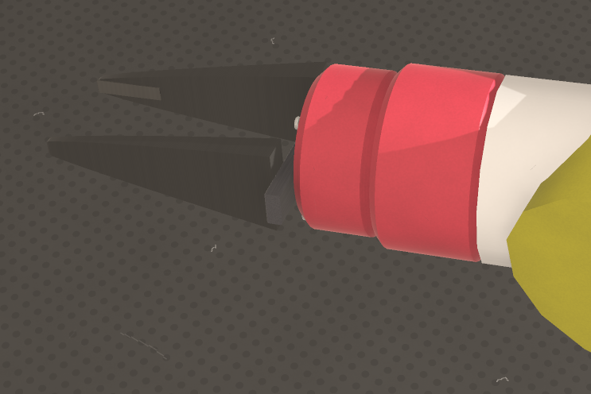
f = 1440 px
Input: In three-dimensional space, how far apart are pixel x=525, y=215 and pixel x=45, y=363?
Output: About 40cm apart.
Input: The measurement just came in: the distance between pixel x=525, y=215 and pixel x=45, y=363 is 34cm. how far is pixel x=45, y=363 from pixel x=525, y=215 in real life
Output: It comes to 34cm.
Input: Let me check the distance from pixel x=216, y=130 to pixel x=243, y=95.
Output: 27.5cm
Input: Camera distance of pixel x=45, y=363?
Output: The camera is 69.6cm from pixel x=45, y=363.
